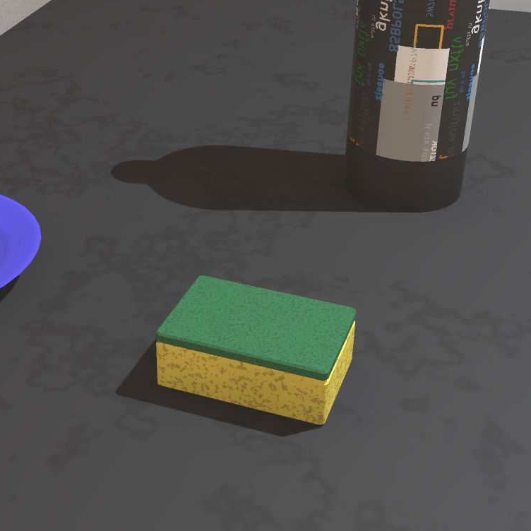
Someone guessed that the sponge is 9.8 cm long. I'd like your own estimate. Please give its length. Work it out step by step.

Distance from the camera ~ 47.0 cm
Endpoints: (161, 323), (347, 369)
Size in the image = sqrt((347 - 161)**2 + (369 - 323)**2) = 192 px
Focal length ~ 920 px
Physical size = distance from the camera * size in the image / focal length = 47.0 * 192 / 920 = 9.8 cm
